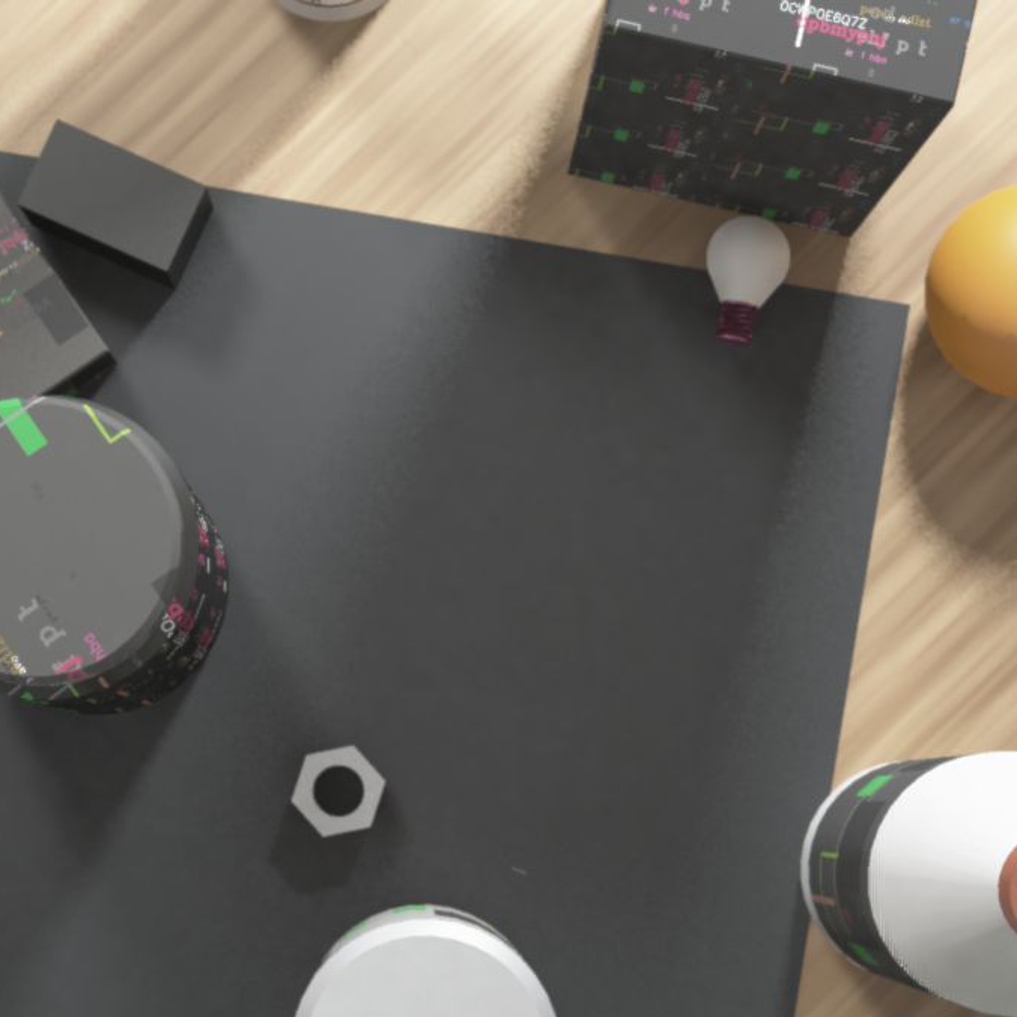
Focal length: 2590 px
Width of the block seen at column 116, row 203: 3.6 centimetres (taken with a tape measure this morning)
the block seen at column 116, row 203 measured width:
3.6 centimetres
